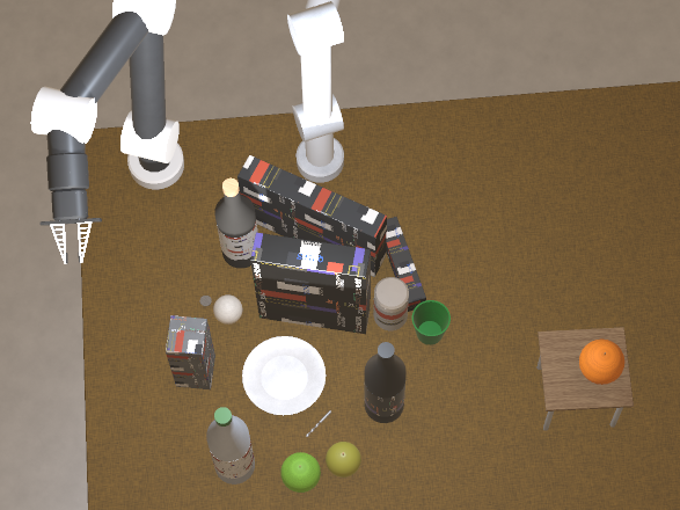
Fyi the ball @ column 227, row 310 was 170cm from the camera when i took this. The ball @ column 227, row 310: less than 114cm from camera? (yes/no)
no
